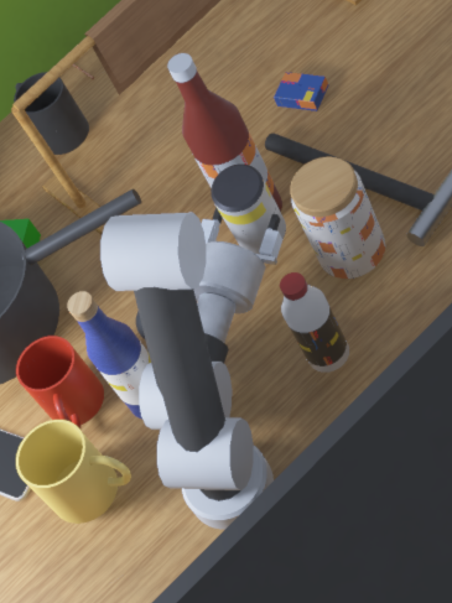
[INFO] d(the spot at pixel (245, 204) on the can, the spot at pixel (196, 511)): 0.36 metres
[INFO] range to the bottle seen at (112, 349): 1.64 metres
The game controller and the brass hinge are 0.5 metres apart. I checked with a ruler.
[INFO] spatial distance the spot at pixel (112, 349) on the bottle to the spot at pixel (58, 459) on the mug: 0.19 metres
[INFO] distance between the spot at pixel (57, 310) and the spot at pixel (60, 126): 0.29 metres
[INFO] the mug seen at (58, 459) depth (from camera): 1.74 metres
